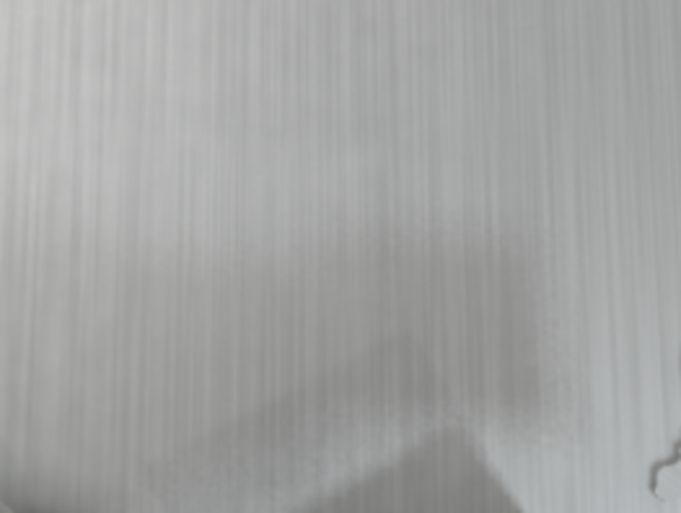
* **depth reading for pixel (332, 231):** 24 cm
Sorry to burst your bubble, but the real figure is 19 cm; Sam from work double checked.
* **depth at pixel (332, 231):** 19 cm
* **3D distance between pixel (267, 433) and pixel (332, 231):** 3 cm
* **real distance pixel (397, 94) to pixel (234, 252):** 3 cm
